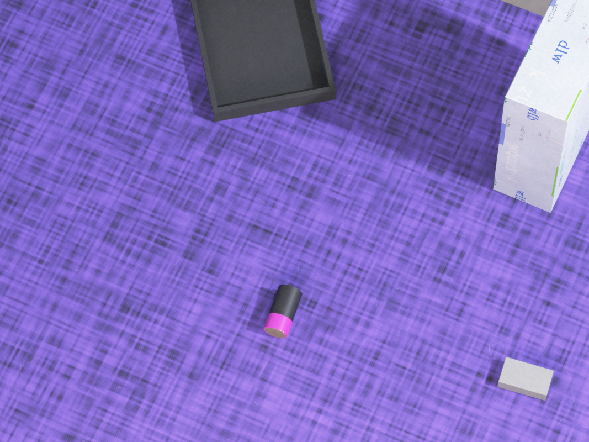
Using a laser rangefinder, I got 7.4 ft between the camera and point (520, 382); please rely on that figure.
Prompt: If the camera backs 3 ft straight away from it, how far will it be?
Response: 10.4 ft.

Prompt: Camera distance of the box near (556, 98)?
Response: About 7.1 ft.

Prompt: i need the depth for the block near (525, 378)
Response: About 7.4 ft.

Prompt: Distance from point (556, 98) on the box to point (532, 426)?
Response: About 1.1 ft.

